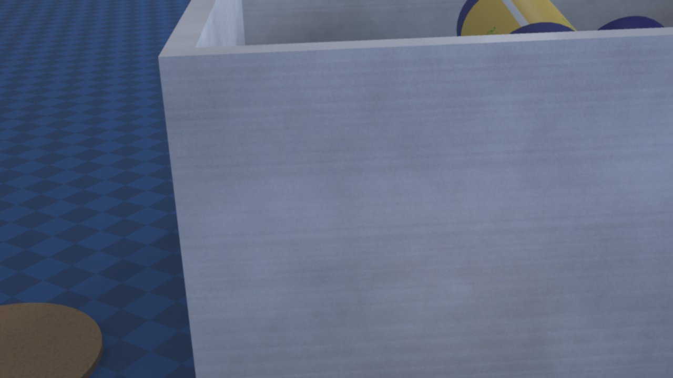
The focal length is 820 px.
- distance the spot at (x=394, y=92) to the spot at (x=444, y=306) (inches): 3.6
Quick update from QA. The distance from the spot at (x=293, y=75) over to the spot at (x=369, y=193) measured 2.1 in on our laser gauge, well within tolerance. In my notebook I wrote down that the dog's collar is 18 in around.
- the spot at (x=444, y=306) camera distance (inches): 13
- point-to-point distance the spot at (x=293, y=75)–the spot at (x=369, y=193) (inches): 2.1
